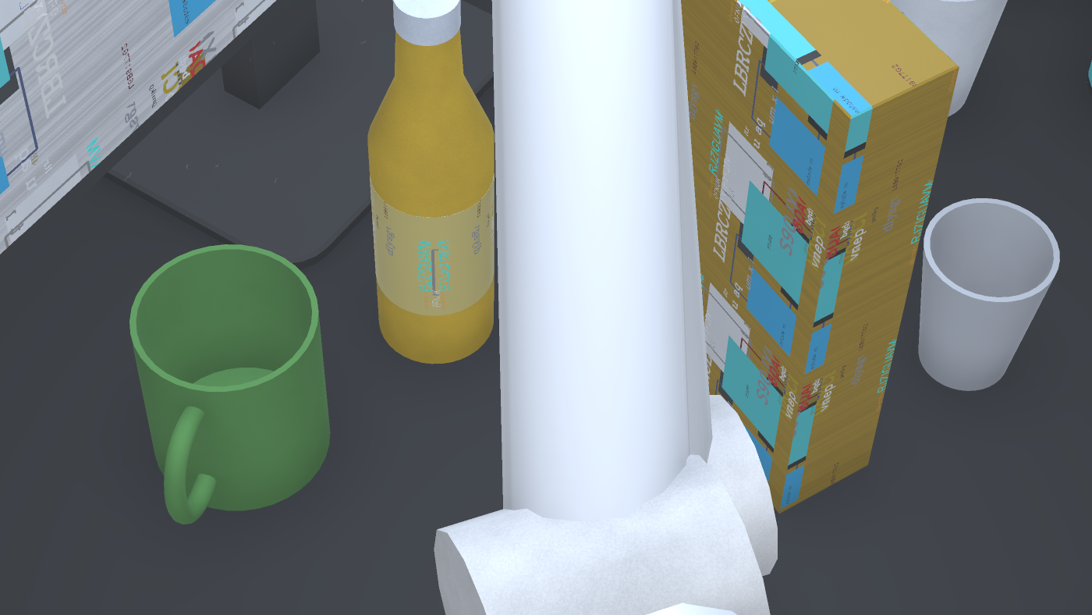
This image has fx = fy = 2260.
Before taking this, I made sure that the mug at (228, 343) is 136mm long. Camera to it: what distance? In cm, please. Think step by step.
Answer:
Physical span = 13.6 cm, as given
Endpoints: (209, 246), (262, 507)
Span in the image = √((262 − 209)² + (507 − 246)²) = 266 px
Depth = focal length × physical span ÷ span in the image = 2260 × 13.6 ÷ 266 = 115.5 cm
